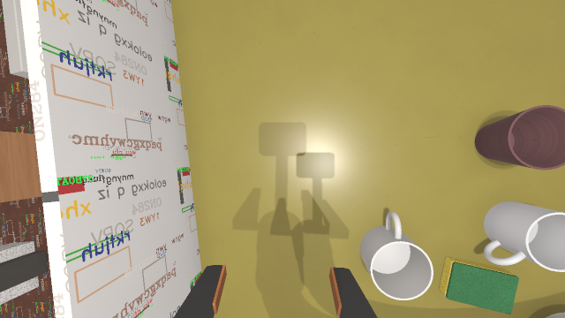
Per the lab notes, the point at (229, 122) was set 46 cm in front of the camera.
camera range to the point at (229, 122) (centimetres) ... 46
